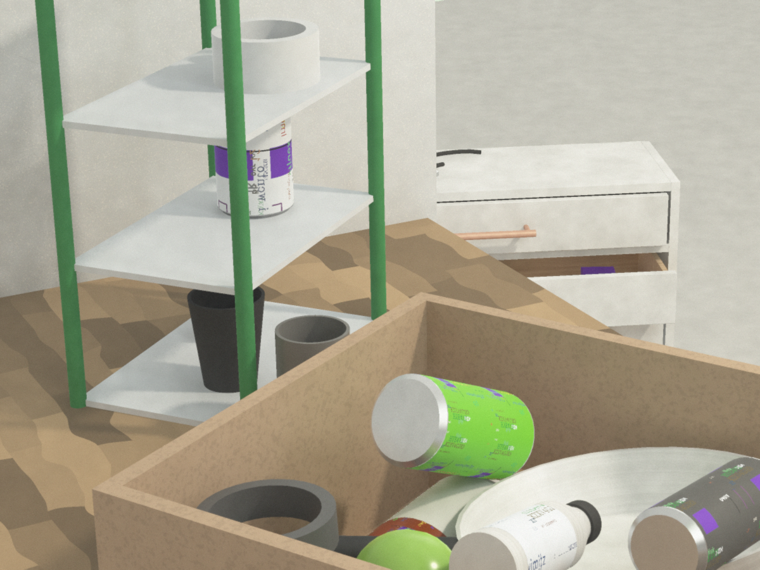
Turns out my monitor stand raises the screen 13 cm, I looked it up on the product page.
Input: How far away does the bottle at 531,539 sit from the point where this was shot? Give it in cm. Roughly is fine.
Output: 114 cm.
